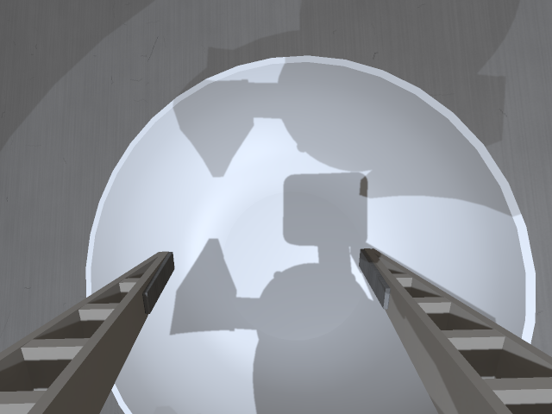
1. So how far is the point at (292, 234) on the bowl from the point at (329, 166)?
4.2 centimeters.
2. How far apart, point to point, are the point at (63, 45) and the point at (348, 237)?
24.2 centimeters.
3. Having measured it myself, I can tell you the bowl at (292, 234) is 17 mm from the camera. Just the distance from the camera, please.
It looks closer to 17.3 centimeters, so I'd double-check that 17 mm.
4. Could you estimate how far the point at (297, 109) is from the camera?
16.1 centimeters.
